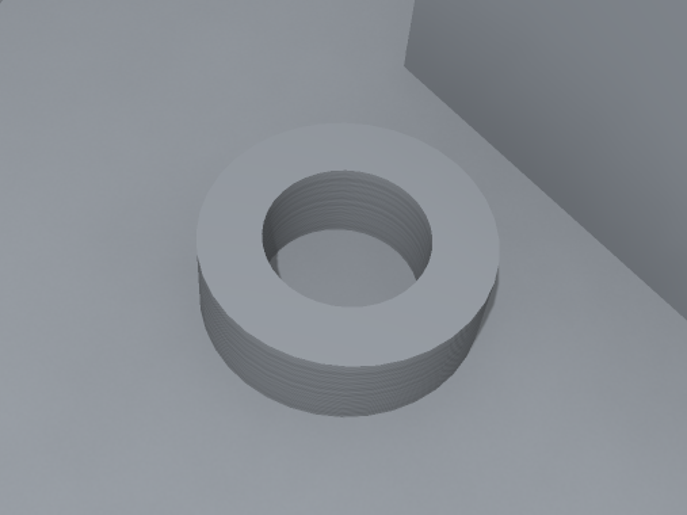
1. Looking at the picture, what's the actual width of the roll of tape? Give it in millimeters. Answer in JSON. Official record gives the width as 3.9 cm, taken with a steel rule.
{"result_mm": 39}
